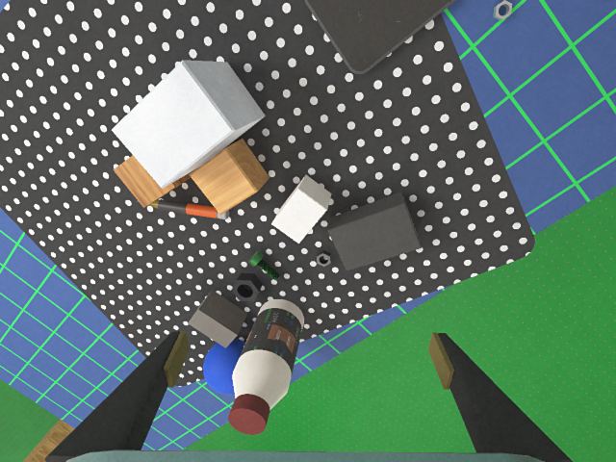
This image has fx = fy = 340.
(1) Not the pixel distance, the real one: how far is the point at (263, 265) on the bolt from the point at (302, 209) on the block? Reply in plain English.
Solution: Just about 91mm.
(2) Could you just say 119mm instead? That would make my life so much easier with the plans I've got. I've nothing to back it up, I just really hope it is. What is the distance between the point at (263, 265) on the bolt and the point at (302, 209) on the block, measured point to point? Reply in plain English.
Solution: My estimate is 91mm.
